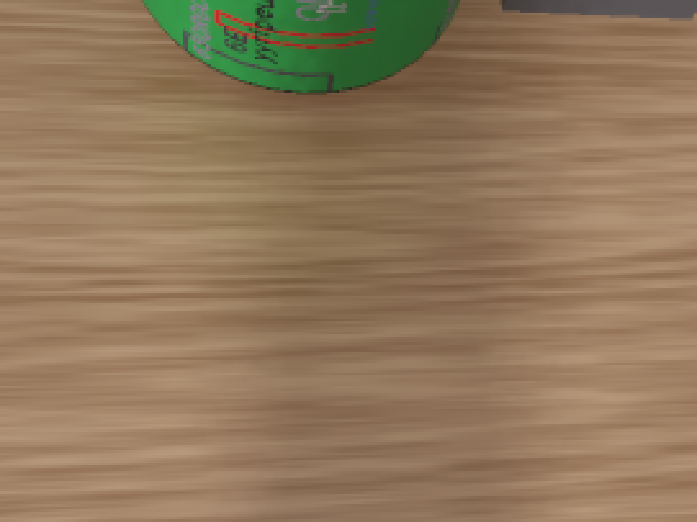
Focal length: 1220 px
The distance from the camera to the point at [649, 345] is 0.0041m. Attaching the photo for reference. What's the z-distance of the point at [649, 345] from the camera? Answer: That 0.0041m doesn't fit this picture. I'd estimate 0.251m.
